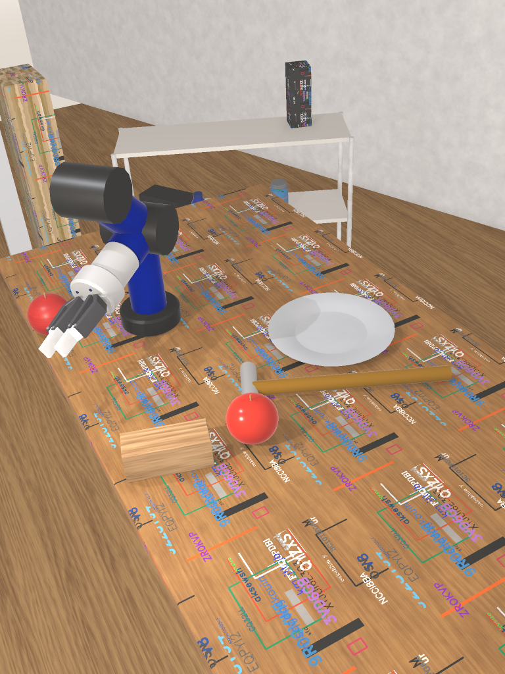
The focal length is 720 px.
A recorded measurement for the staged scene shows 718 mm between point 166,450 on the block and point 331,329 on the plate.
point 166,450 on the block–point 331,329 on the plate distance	718 mm
